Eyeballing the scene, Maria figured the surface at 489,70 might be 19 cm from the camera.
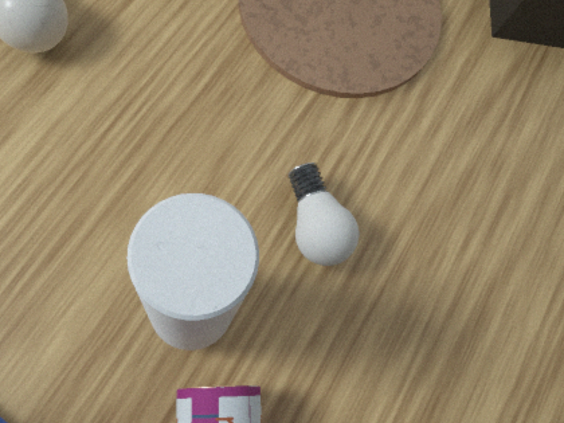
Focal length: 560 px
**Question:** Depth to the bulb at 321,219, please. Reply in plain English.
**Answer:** 19 cm.

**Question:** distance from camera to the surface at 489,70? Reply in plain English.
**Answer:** Roughly 24.8 cm from the viewpoint.

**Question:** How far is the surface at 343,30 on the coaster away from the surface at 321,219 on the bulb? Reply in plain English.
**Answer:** approx 9.3 cm

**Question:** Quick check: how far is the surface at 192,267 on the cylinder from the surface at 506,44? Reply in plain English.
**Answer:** About 20 cm.

